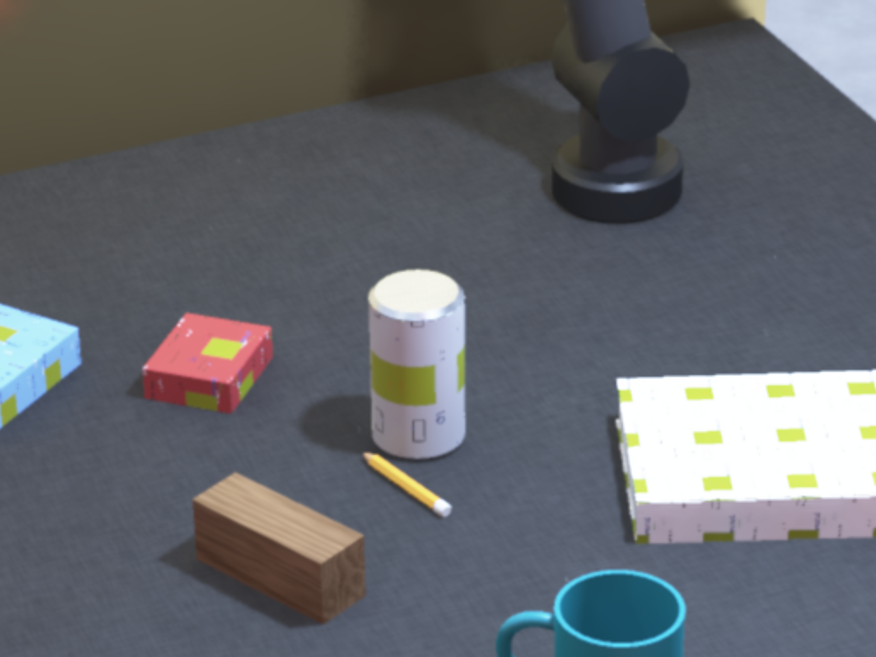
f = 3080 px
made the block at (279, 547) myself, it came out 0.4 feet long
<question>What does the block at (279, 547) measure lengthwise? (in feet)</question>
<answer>0.4 feet</answer>
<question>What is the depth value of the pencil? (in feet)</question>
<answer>6.6 feet</answer>
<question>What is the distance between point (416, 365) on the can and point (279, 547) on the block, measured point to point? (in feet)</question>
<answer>0.6 feet</answer>
